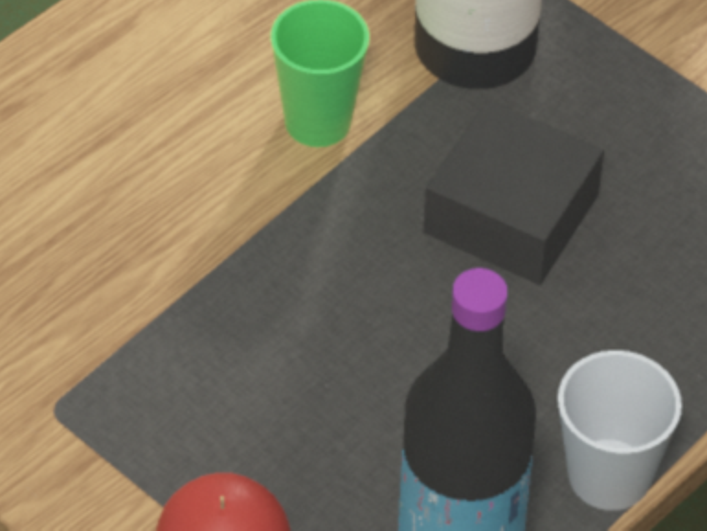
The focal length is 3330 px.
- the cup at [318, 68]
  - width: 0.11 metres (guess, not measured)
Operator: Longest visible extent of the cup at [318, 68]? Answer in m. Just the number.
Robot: 0.1
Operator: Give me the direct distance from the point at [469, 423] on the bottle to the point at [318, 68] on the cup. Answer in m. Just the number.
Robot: 0.46
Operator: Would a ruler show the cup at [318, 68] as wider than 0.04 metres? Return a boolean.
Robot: true
